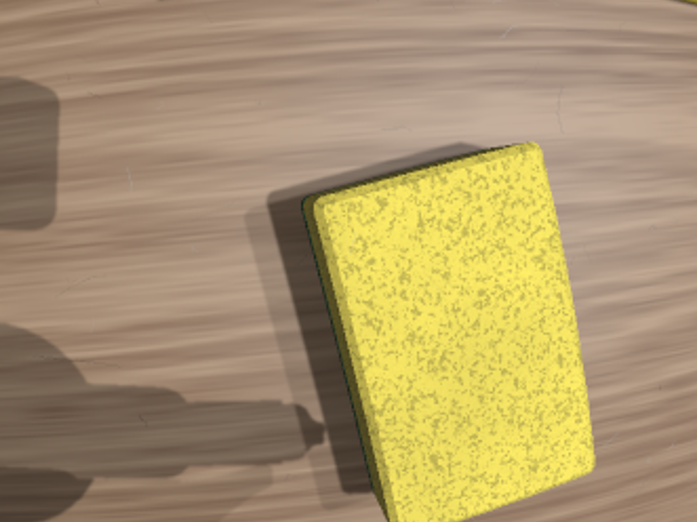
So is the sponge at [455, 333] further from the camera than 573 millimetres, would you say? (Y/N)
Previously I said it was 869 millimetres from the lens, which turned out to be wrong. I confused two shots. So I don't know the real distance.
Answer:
N
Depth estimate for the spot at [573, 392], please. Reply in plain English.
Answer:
Somewhere near 172 millimetres.
